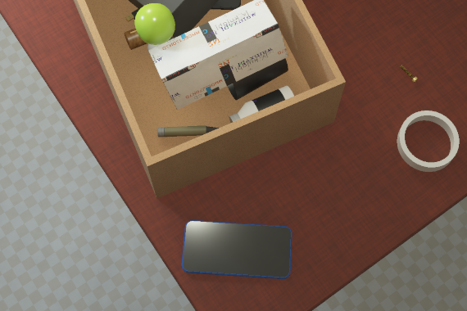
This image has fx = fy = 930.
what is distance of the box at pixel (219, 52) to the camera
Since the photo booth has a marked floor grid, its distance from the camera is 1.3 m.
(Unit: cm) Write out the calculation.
Distance ≈ 130.0 cm (given)
No estimate is needed, so the answer is 130.0 cm.
